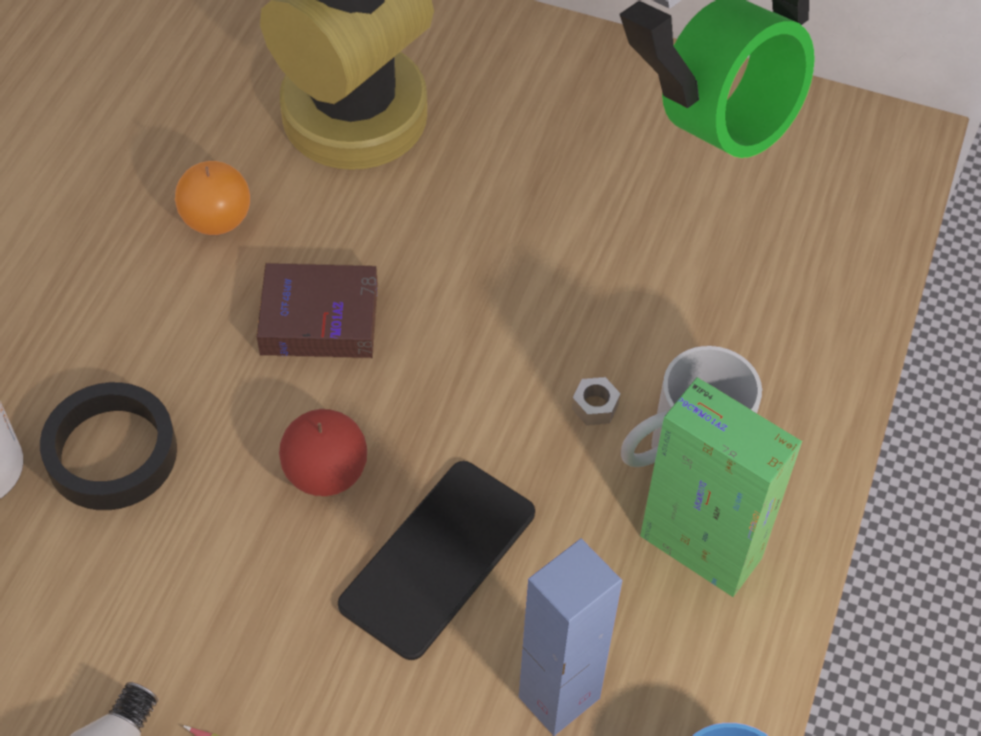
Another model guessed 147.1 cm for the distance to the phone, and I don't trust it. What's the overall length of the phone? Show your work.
Depth ≈ 118.0 cm
Opposite edges: (372, 636), (498, 481)
Span in the image = √((498 - 372)² + (636 - 481)²) = 200 px
Focal length ≈ 1620 px
True span = depth · span in the image / focal length = 118.0 · 200 / 1620 = 14.6 cm
